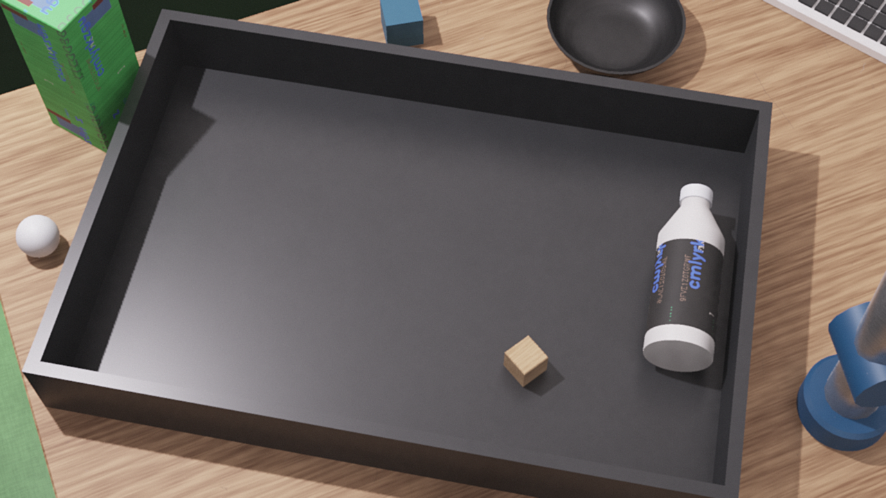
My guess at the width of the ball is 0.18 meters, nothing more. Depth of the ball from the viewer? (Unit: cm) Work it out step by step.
True size ≈ 3.9 cm
Endpoints: (16, 236), (59, 236)
Apparent size = 59 − 16 = 43 px
Focal length ≈ 1320 px
Depth = focal length × true size / apparent size = 1320 × 3.9 / 43 = 119.7 cm
